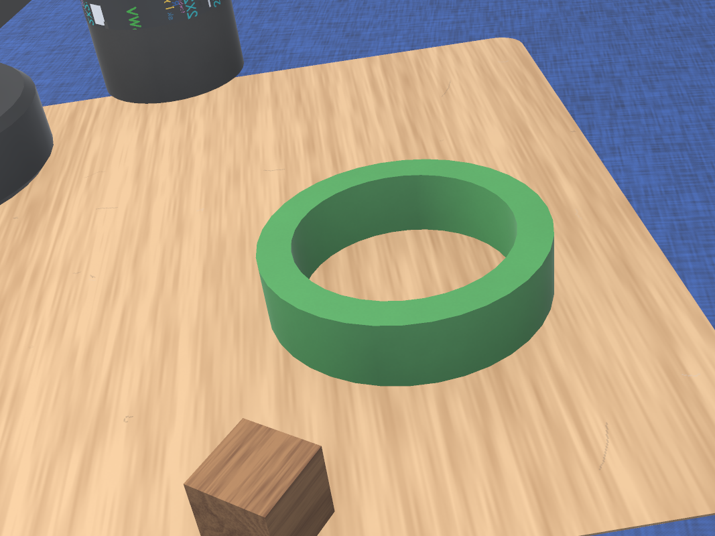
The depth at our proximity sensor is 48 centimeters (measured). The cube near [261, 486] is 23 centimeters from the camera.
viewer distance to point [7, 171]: 41.3 centimeters
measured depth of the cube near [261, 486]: 23 centimeters
